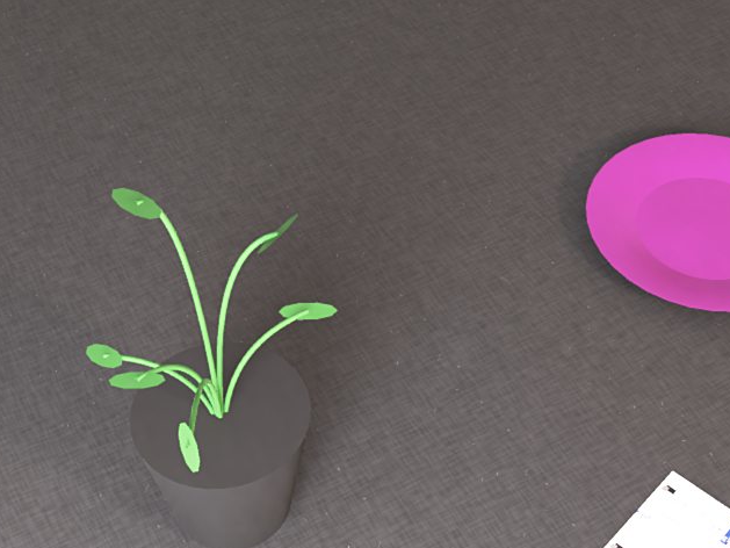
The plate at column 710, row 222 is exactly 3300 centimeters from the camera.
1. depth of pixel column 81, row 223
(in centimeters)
145 centimeters.
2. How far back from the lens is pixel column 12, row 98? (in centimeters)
158 centimeters.
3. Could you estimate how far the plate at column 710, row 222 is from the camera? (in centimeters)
I think there's been a mix-up: it looks like 144 centimeters, not 3300 centimeters.
